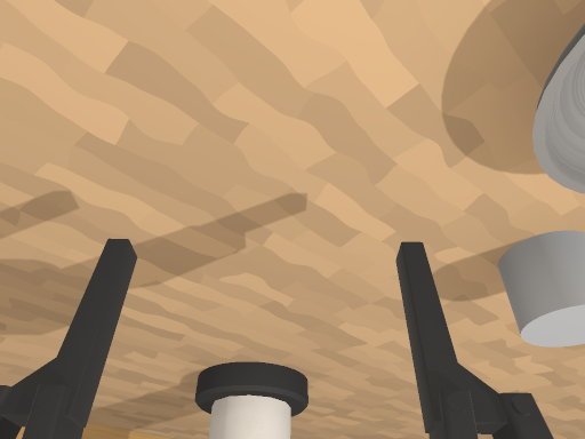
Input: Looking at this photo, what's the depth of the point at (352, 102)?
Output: 5.5 in.
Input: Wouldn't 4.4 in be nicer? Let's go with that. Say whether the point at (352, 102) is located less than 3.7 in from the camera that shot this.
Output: Nope.
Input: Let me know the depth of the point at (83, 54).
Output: 5 in.
